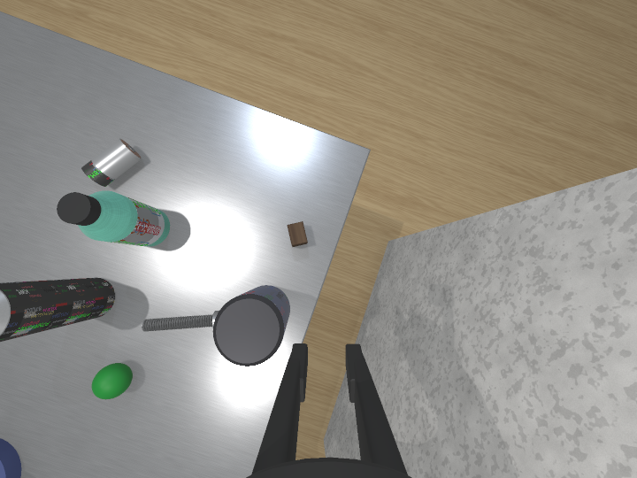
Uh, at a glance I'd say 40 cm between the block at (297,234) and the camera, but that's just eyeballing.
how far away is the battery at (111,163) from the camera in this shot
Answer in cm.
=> 33.9 cm
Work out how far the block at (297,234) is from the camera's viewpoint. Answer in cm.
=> 34.3 cm
